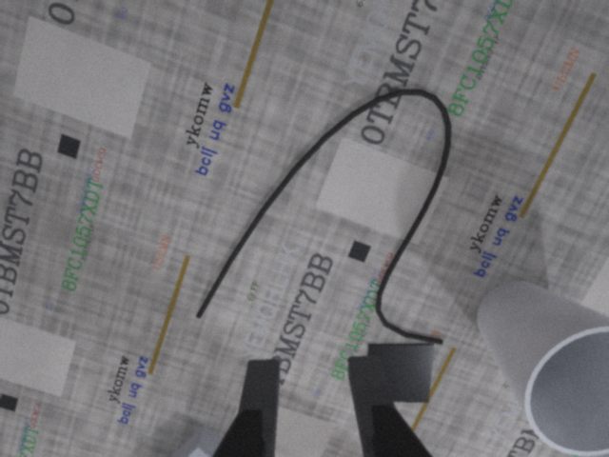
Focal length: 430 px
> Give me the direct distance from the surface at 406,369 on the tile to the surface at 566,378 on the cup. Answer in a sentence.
The 3D distance between the surface at 406,369 on the tile and the surface at 566,378 on the cup comes to 0.113 m.
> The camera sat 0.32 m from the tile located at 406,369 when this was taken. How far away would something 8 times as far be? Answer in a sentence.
It works out to 2.56 m.
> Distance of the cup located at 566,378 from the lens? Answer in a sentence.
The distance from the camera to the cup located at 566,378 is 0.277 m.
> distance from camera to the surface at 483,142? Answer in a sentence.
The distance from the camera to the surface at 483,142 is 0.281 m.
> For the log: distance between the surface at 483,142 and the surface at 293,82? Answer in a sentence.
A straight line from the surface at 483,142 to the surface at 293,82 would be 0.13 m long.
